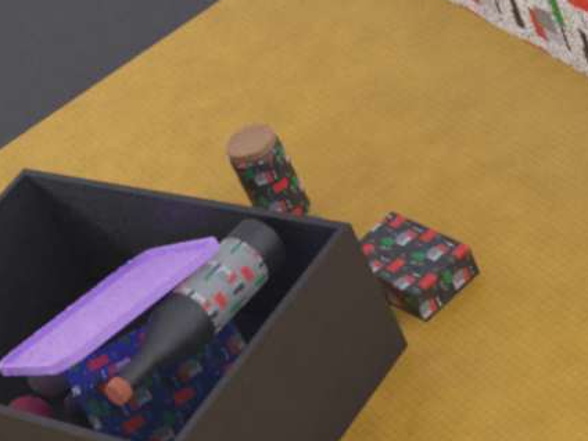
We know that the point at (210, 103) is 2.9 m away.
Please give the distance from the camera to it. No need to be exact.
2.9 m.
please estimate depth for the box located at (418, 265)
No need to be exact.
2.4 m.
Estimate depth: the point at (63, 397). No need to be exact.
2.5 m.
